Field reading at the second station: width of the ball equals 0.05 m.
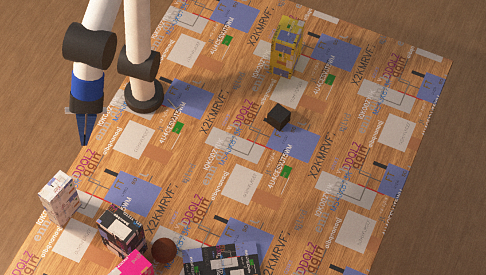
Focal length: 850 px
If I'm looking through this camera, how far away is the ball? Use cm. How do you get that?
True size = 5.0 cm, as given
Edges: (151, 250), (176, 250)
Apparent size = 176 − 151 = 25 px
Depth = focal length × true size / apparent size = 850 × 5.0 / 25 = 170.0 cm
